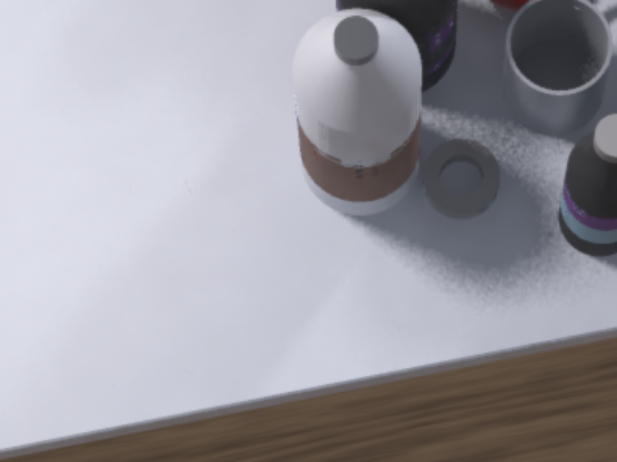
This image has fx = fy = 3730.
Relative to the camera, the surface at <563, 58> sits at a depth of 2.77 m.
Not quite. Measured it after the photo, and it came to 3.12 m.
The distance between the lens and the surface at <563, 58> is 3.12 m.
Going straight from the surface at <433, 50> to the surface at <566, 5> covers 0.11 m.
